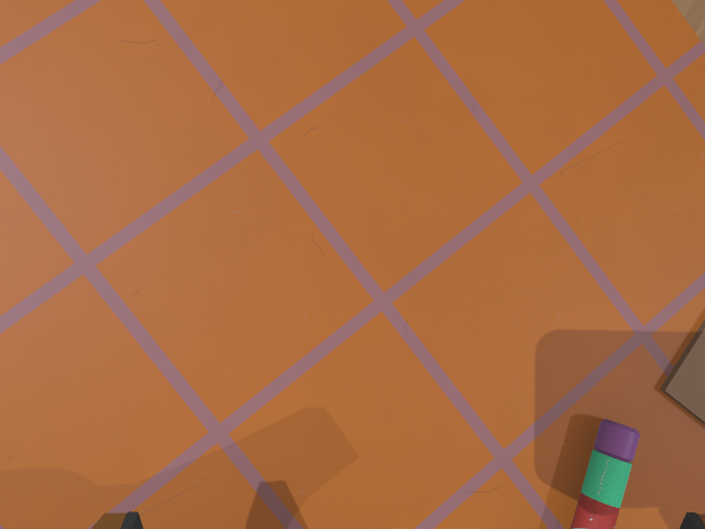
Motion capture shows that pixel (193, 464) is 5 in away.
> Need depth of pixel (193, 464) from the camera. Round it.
5 in
